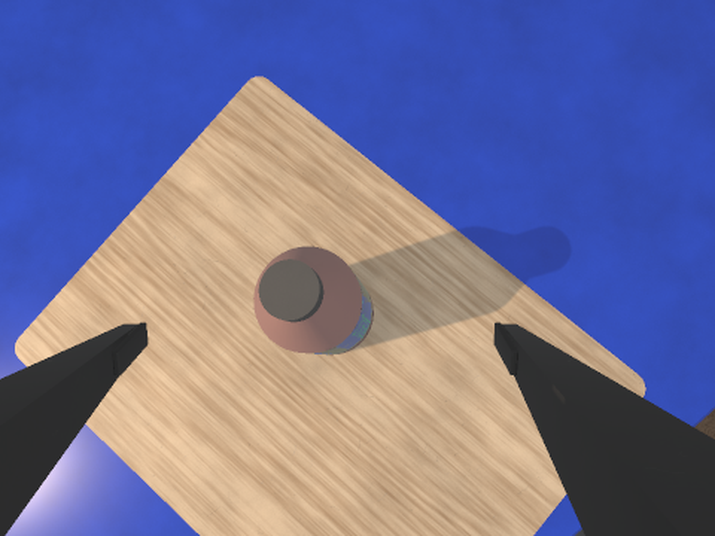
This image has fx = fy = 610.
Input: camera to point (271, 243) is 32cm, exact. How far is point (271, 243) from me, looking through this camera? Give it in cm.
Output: That's 32 cm.
